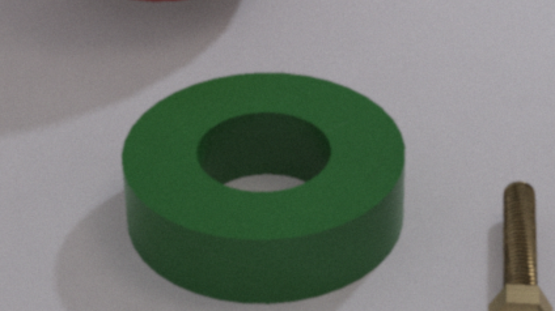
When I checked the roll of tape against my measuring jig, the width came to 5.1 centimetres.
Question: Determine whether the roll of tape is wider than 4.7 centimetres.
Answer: Yes

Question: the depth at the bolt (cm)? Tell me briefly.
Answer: The bolt is at a depth of 31.4 centimetres.

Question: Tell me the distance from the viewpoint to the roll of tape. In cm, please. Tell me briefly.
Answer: The depth of the roll of tape is 31.9 centimetres.

